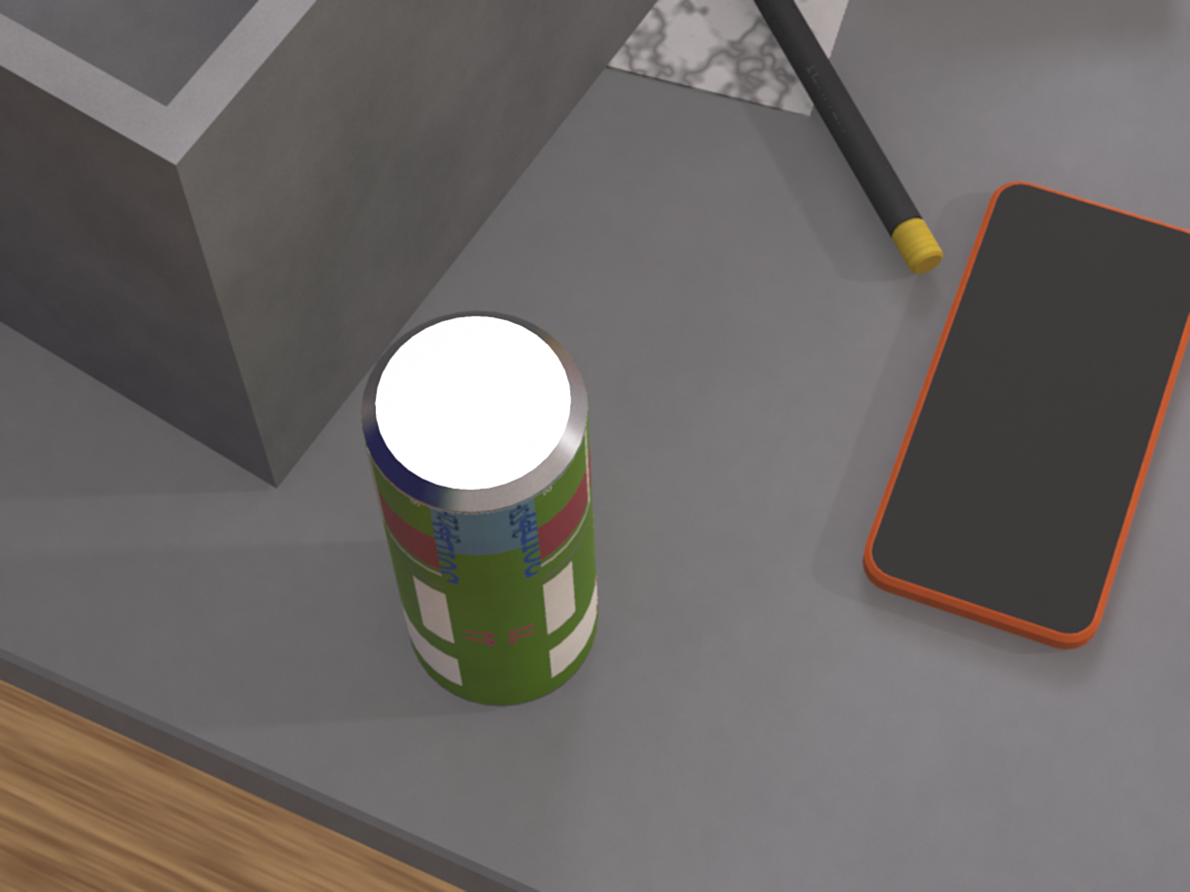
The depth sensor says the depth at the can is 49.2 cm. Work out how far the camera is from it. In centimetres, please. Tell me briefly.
49.2 cm.
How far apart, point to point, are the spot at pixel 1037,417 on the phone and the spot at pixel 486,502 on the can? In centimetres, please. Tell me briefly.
Straight line: 18.3 cm.
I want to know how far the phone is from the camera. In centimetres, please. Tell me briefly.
That's 61.8 cm.
